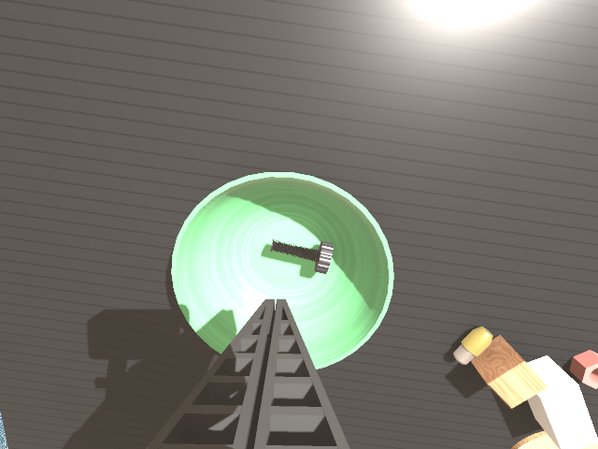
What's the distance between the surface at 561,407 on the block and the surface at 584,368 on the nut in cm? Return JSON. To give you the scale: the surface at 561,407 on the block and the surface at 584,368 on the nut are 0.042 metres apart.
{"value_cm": 4.2}
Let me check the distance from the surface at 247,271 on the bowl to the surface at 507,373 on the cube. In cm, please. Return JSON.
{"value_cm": 21.7}
